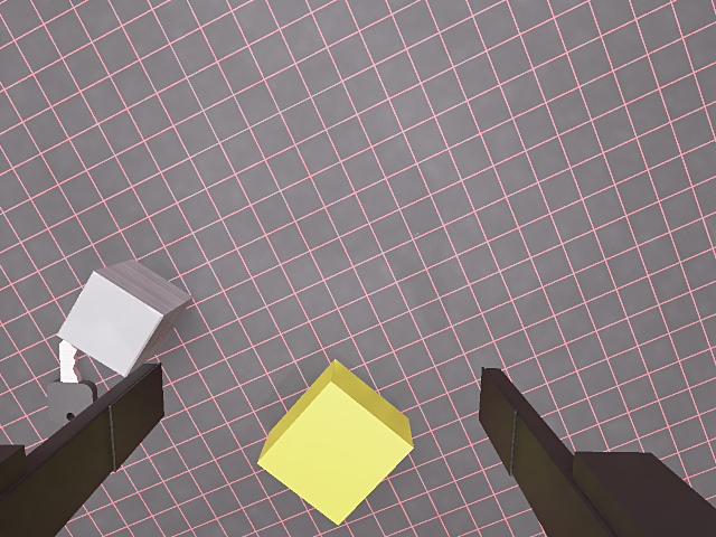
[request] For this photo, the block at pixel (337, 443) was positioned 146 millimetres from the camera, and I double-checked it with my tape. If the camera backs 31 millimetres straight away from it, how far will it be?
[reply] 177 millimetres
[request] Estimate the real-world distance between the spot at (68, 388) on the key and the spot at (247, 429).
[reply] 65 millimetres
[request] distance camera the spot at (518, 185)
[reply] 148 millimetres
